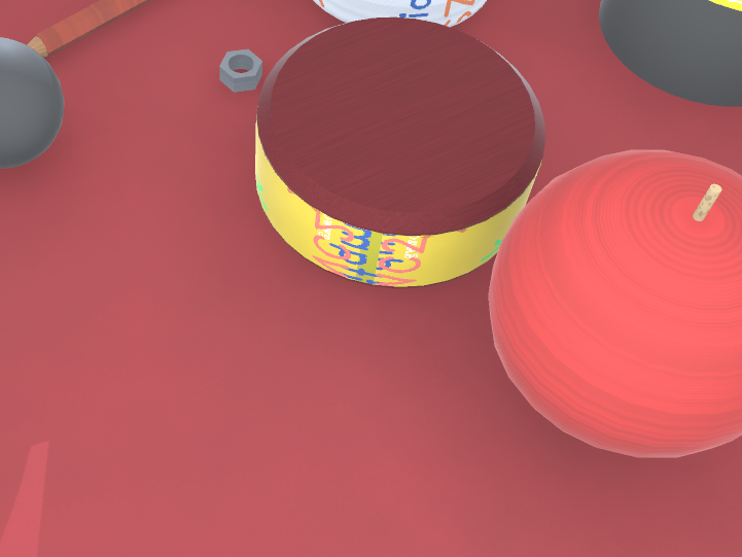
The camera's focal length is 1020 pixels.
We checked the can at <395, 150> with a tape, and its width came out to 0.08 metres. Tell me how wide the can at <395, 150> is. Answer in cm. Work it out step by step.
True size ≈ 8.0 cm (given)
No estimate is needed, so the answer is 8.0 cm.
